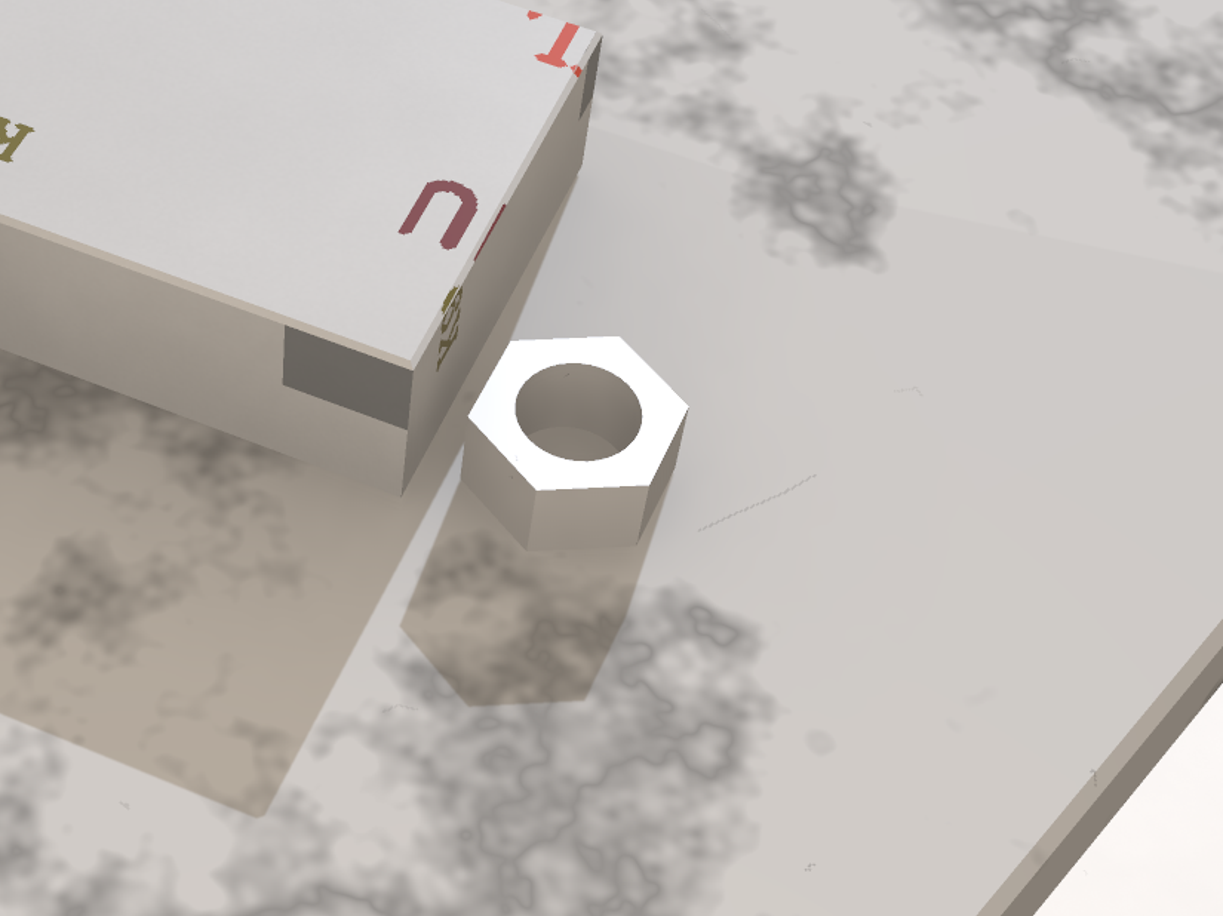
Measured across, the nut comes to 3 centimetres.
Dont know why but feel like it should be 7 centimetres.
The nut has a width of 3 centimetres.
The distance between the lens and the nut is 37 centimetres.
